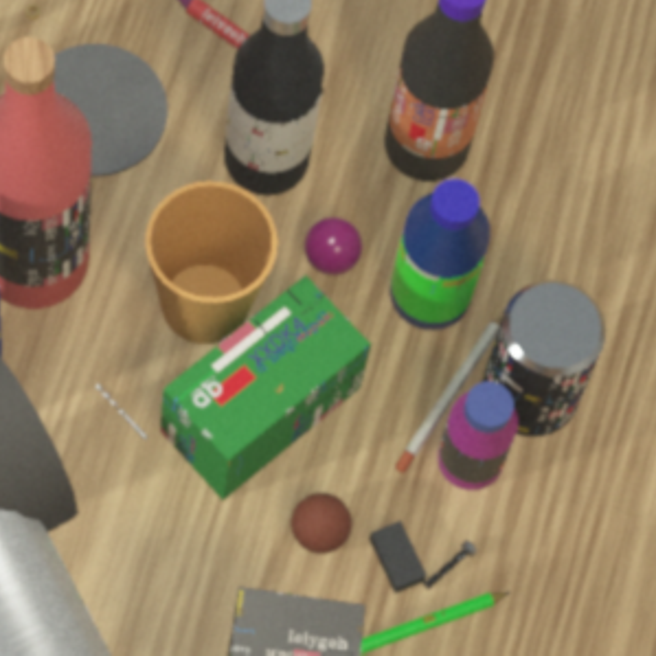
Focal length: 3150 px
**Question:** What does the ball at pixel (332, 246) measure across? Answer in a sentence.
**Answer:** Measured across, the ball at pixel (332, 246) comes to 0.04 m.

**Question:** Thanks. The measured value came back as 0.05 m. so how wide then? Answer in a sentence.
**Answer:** Width-wise, the ball at pixel (332, 246) comes in at 0.05 m.

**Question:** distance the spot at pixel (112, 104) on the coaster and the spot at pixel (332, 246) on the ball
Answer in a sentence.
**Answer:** The segment joining the spot at pixel (112, 104) on the coaster and the spot at pixel (332, 246) on the ball has a length of 0.25 m.

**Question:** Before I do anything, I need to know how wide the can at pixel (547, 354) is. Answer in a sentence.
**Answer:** Edge to edge, the can at pixel (547, 354) spans 0.08 m.

